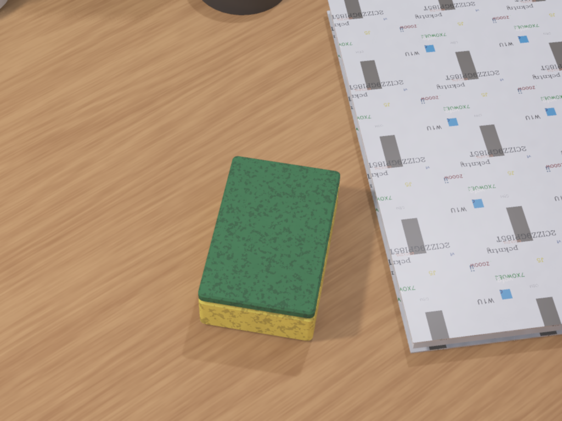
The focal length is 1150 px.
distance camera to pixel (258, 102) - 67.8 centimetres
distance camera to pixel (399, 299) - 59.9 centimetres
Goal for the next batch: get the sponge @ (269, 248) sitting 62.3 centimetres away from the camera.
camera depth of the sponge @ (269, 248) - 58.2 centimetres
